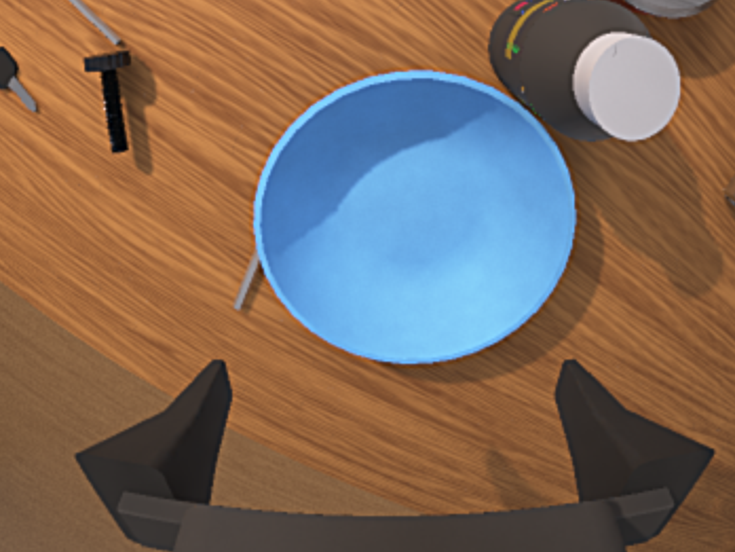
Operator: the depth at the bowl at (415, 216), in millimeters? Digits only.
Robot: 253
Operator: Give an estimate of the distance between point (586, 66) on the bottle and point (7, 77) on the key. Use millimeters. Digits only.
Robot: 286
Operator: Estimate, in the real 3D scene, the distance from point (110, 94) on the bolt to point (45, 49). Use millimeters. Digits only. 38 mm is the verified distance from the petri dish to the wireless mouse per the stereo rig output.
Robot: 58
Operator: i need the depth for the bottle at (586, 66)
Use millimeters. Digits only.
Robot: 124
